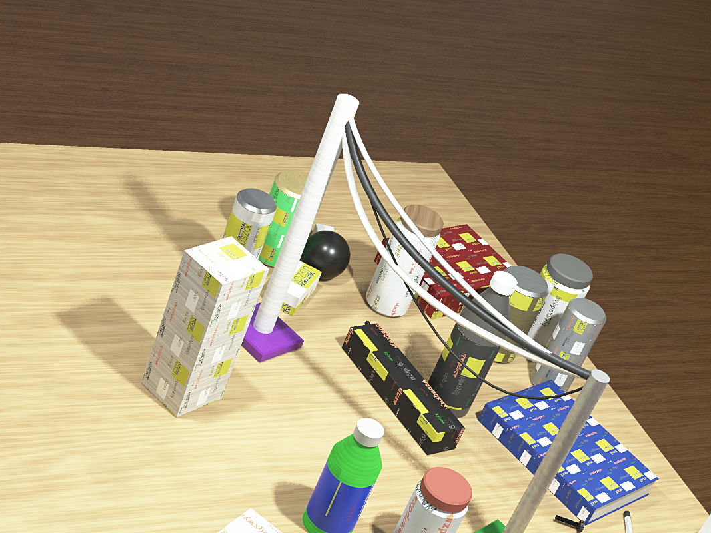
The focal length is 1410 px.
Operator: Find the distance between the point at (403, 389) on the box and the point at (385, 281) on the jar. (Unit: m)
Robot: 0.2
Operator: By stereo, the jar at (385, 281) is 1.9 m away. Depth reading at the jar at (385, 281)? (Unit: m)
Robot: 1.9
